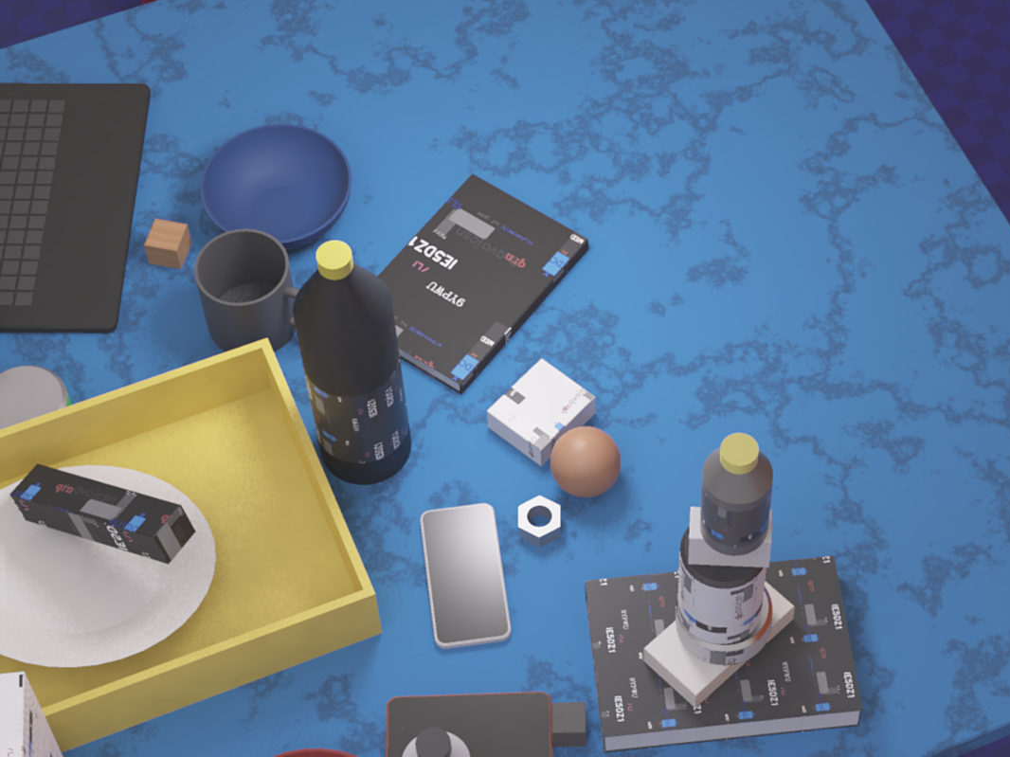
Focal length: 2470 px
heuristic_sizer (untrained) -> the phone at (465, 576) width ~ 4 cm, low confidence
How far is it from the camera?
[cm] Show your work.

Actual size ≈ 6.8 cm
Edges: (428, 580), (501, 571)
Apparent size = sqrt((501 - 428)^2 + (580 - 571)^2) = 74 px
Distance from the camera = focal length * actual size / apparent size = 2470 * 6.8 / 74 = 227.0 cm
